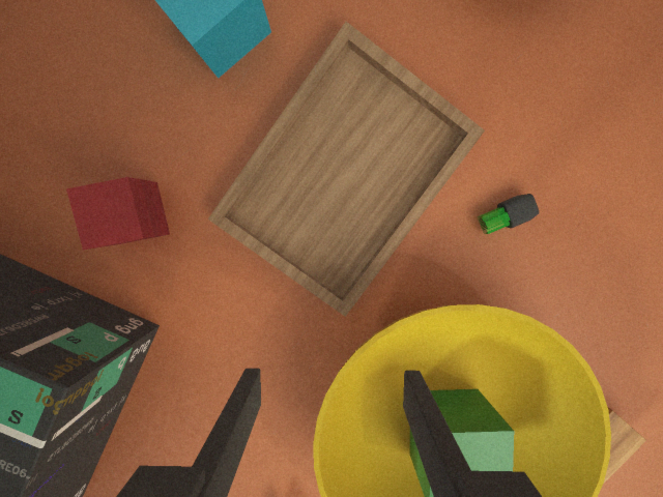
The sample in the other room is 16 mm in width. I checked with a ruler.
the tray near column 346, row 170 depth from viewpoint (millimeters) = 219
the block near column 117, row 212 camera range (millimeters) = 190
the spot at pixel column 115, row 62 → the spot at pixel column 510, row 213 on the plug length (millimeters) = 257
